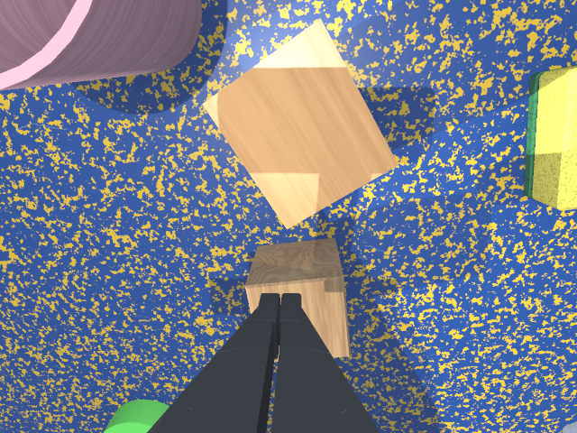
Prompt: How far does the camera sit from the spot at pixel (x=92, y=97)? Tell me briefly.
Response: The camera is 17.5 centimetres from the spot at pixel (x=92, y=97).

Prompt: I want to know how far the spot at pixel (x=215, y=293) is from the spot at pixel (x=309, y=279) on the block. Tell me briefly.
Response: They're about 8.6 centimetres apart.

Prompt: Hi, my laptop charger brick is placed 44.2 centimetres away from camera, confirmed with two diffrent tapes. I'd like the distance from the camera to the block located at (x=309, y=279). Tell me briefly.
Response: Around 15.3 centimetres.

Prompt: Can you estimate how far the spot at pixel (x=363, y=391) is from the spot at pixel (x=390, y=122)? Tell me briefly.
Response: Around 18.9 centimetres.

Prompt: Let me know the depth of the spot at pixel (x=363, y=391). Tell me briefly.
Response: It's roughly 23.5 centimetres from the lens.

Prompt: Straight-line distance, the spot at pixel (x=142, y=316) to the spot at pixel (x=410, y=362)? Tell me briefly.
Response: Around 18.8 centimetres, point to point.

